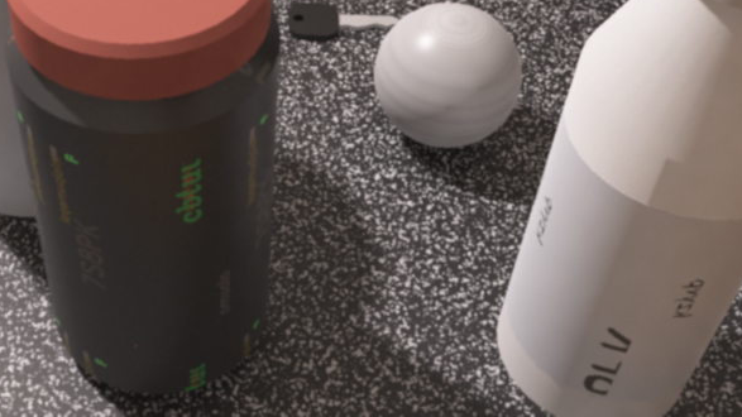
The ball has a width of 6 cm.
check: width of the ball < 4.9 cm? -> no
